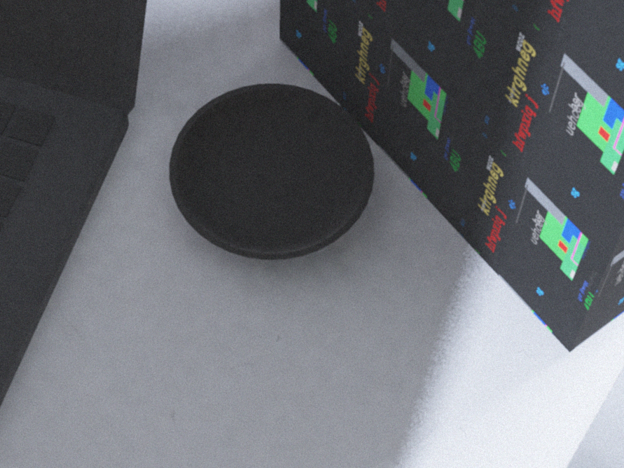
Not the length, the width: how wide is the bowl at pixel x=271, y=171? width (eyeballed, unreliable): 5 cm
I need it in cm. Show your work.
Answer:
Distance ~ 64.9 cm
Endpoints: (169, 171), (374, 171)
Size in pixels = 374 - 169 = 205 px
Focal length ~ 1510 px
True size = distance * size in pixels / focal length = 64.9 * 205 / 1510 = 8.8 cm
